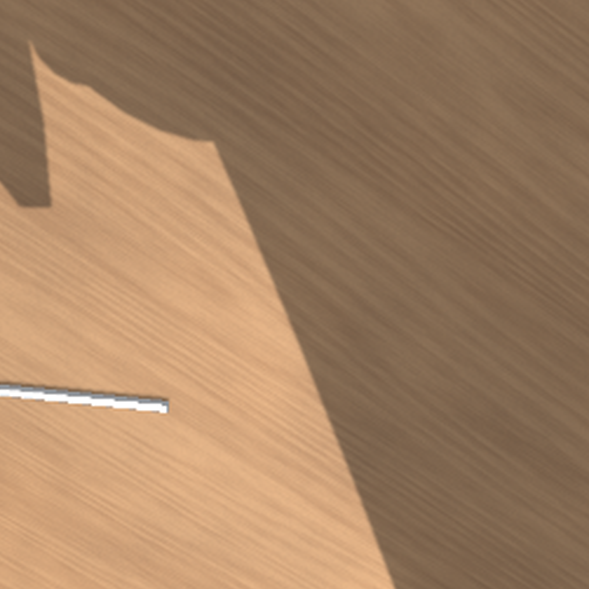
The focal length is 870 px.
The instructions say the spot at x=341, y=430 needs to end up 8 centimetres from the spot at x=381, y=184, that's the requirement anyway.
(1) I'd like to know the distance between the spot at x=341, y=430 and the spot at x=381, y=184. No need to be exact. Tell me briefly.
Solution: The distance from the spot at x=341, y=430 to the spot at x=381, y=184 is 6 centimetres.
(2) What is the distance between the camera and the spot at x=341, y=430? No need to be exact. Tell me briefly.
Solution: Relative to the camera, the spot at x=341, y=430 sits at a depth of 22 centimetres.
